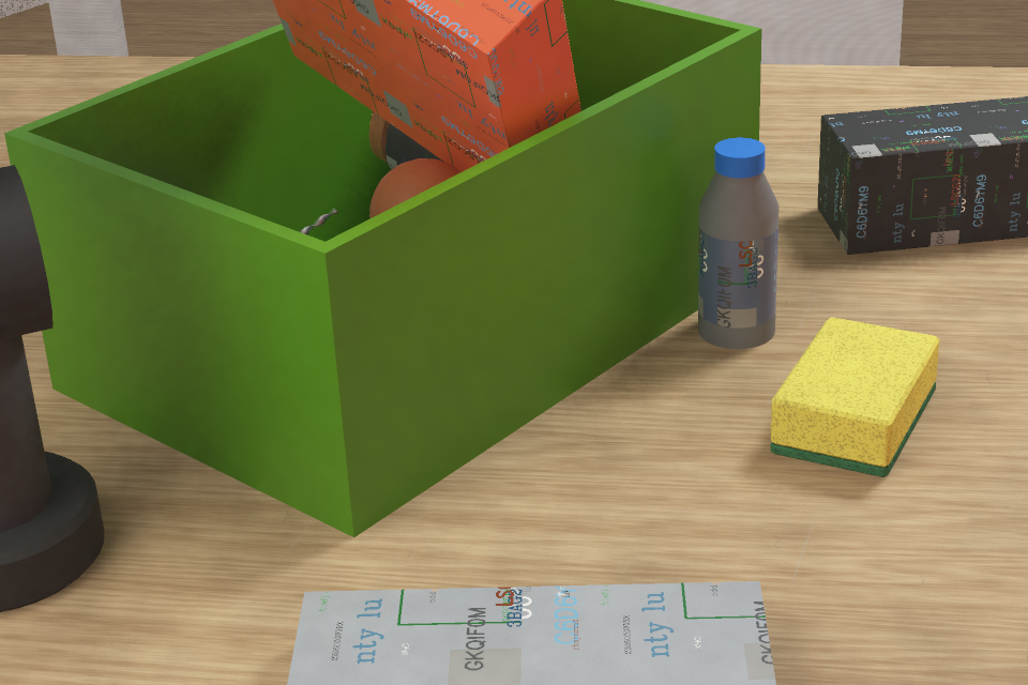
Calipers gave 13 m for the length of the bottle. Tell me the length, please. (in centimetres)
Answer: I think there's been a mix-up: it looks like 13 cm, not 13 m.
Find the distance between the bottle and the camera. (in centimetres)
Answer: about 113 cm
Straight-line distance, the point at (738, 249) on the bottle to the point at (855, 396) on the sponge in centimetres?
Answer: about 13 cm
